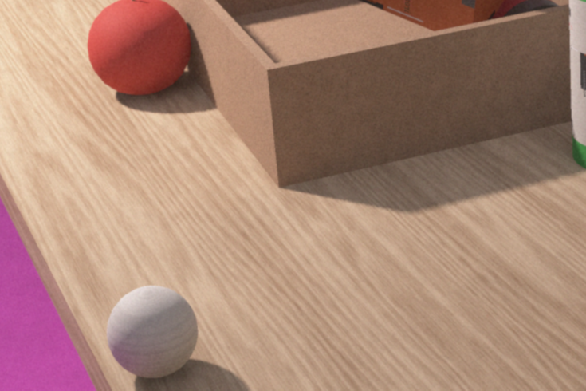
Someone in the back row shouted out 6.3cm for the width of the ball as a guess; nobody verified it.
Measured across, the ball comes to 4.2cm.
